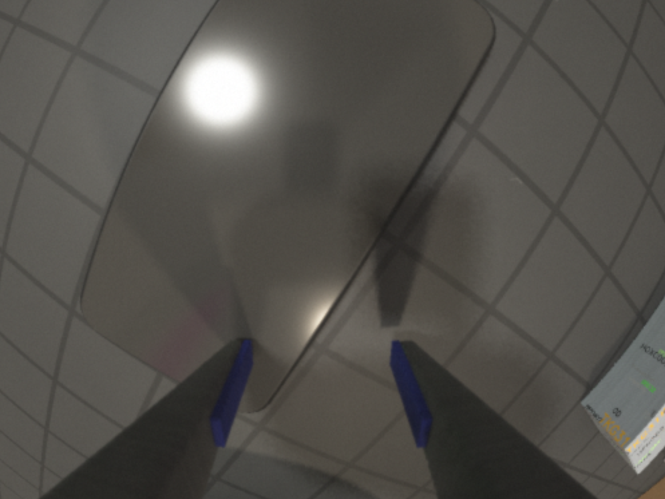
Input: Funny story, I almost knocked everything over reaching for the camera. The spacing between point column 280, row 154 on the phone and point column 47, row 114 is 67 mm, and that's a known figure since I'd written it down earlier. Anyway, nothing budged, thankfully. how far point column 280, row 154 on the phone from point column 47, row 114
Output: I get 67 mm.
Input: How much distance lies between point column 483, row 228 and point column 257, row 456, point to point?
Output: 93 mm
